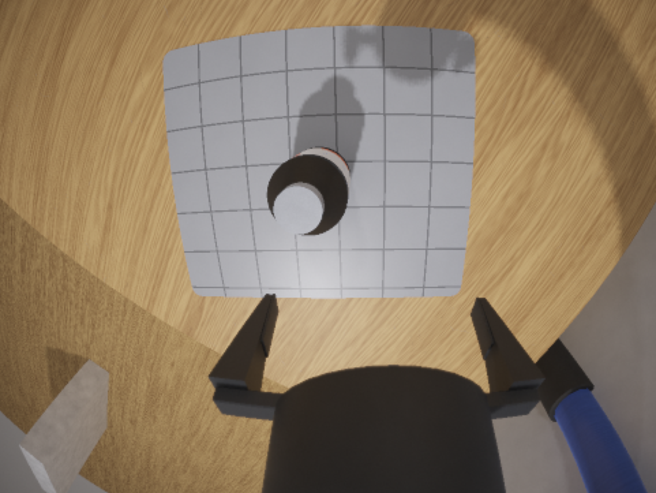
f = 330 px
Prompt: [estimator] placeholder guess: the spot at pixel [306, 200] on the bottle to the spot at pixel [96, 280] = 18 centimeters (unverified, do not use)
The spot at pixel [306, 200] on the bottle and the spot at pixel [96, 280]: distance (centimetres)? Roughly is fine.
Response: 170 centimeters

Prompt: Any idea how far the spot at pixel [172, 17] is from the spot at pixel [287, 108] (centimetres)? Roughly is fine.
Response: 17 centimeters

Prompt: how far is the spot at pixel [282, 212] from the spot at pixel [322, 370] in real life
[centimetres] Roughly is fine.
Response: 27 centimeters

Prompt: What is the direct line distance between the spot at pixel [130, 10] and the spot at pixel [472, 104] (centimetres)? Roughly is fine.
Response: 38 centimeters

